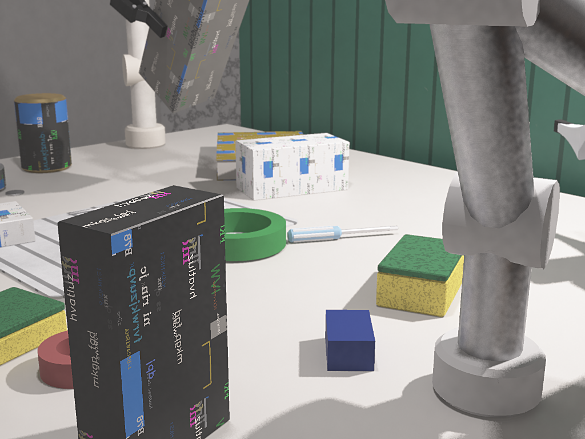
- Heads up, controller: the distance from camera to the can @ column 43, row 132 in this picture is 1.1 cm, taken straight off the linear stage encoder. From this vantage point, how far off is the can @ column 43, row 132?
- It looks closer to 1.088 m, so I'd double-check that 1.1 cm.
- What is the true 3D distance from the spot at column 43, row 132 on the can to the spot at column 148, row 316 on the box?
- 0.77 m
